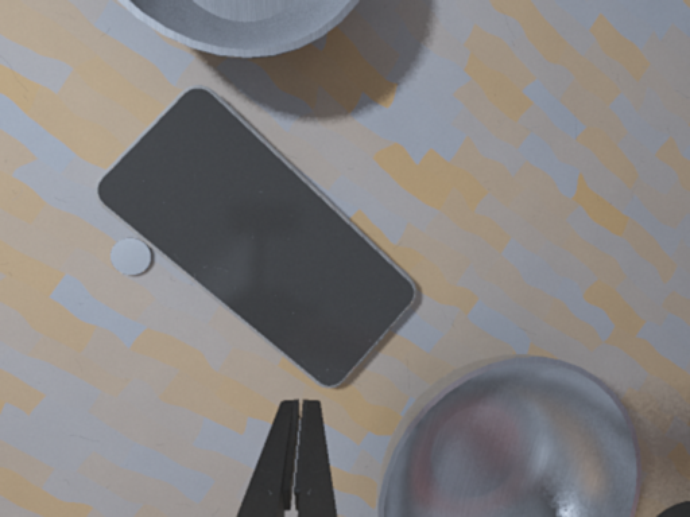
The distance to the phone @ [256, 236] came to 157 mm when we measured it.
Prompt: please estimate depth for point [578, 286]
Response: 193 mm

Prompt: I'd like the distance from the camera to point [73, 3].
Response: 144 mm

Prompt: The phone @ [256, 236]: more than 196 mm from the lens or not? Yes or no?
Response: no

